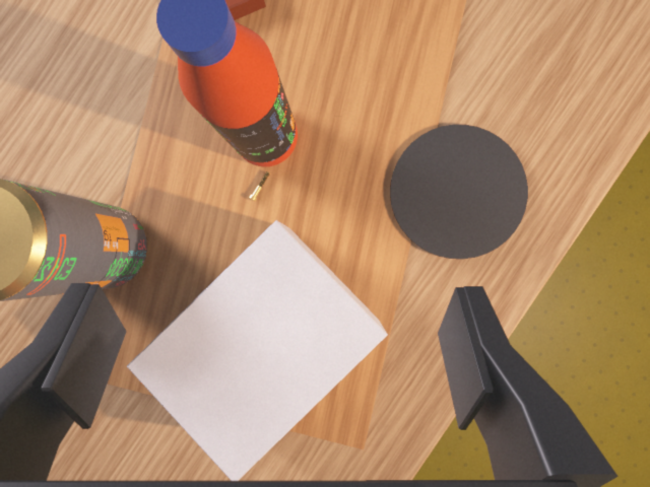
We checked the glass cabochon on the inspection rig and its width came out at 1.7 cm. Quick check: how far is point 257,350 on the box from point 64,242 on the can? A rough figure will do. Just about 13 cm.
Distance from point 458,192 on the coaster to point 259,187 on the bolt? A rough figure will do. They're about 15 cm apart.
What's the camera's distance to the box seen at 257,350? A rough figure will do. The box seen at 257,350 sits about 26 cm away.
